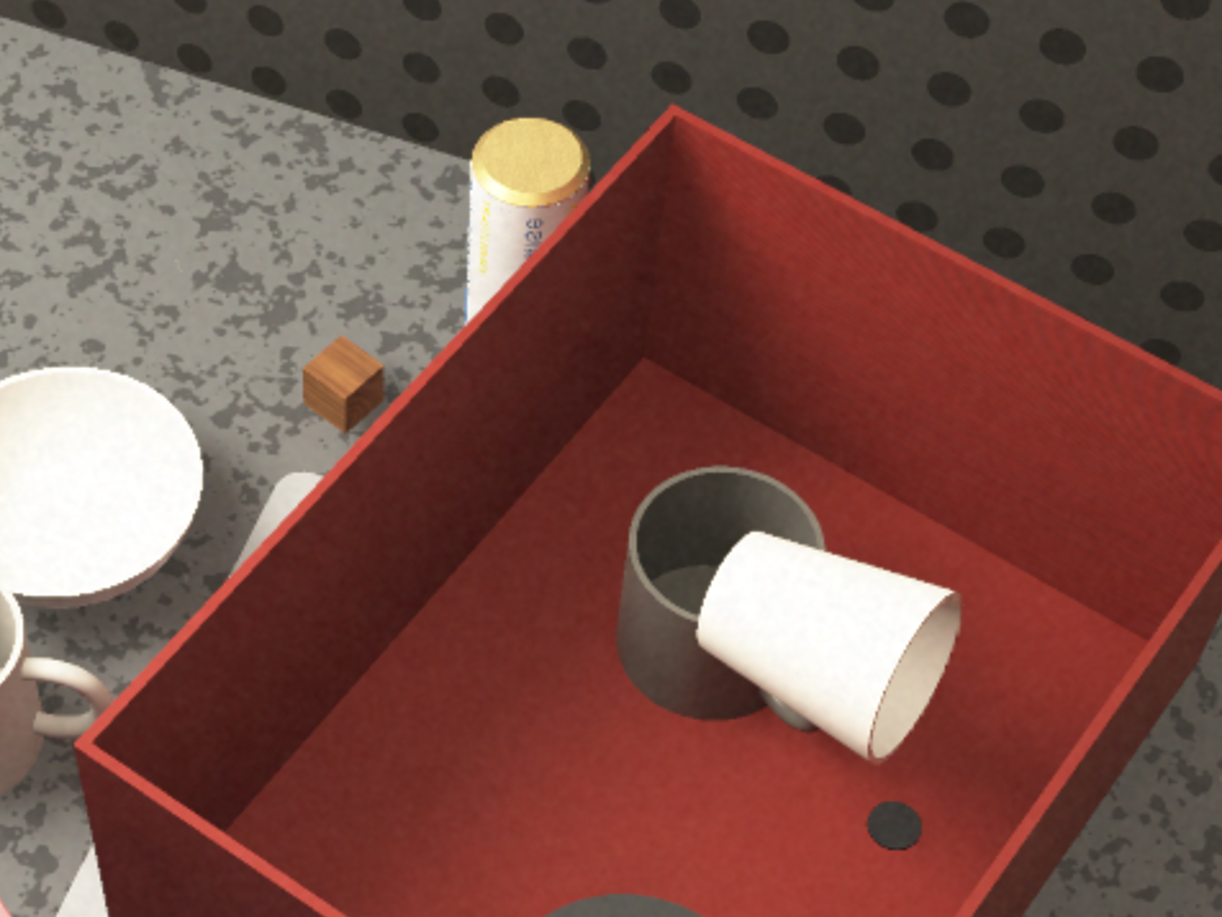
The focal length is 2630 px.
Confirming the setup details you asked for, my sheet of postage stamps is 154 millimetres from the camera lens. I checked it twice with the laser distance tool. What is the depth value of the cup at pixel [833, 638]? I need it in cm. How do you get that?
Physical size ≈ 6.2 cm
Edges: (790, 704), (860, 564)
Apparent size = √((860 − 790)² + (704 − 564)²) = 157 px
Depth = focal length × physical size ÷ apparent size = 2630 × 6.2 ÷ 157 = 103.9 cm
